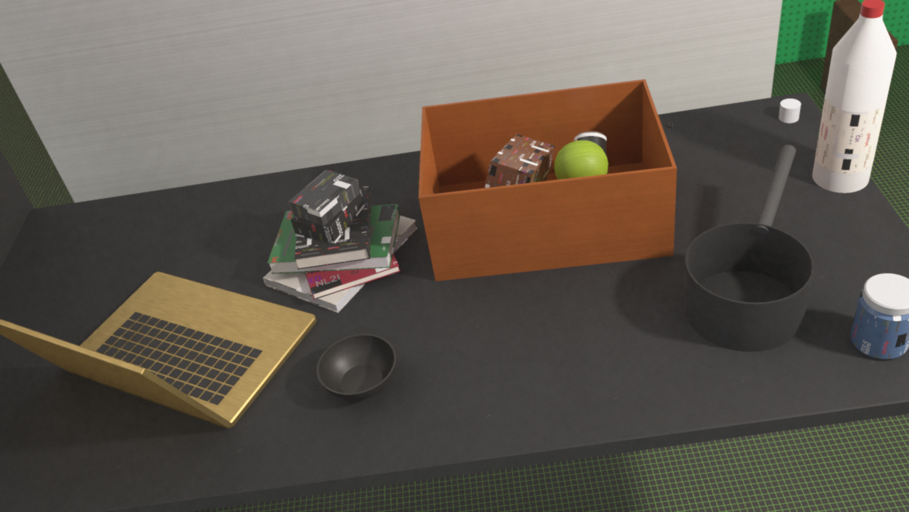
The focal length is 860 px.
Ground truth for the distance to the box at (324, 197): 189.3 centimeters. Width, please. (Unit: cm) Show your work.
Distance from the camera = 189.3 cm (as stated)
Edge pixels: (301, 218), (347, 176)
Size in the image = √((347 − 301)² + (218 − 176)²) = 62 px
True size = distance from the camera × size in the image / focal length = 189.3 × 62 / 860 = 13.6 cm
